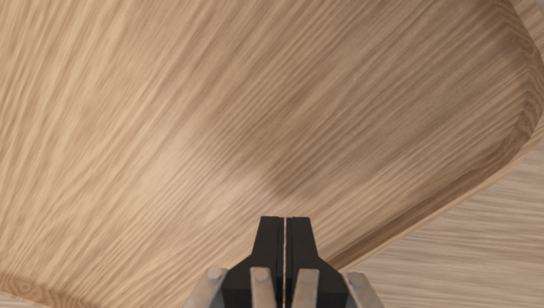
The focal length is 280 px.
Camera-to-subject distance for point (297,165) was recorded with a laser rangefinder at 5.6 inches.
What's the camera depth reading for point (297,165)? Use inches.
5.6 inches
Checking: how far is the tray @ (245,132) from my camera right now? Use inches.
5.2 inches
